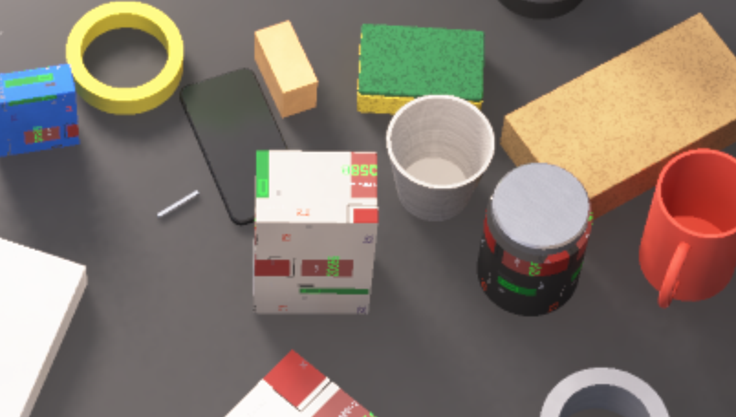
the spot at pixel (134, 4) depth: 8.4ft.
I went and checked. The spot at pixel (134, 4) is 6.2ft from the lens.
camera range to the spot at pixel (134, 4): 6.2ft.
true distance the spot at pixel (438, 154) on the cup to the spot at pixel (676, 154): 0.5ft.
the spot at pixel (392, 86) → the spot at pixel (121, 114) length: 0.6ft.
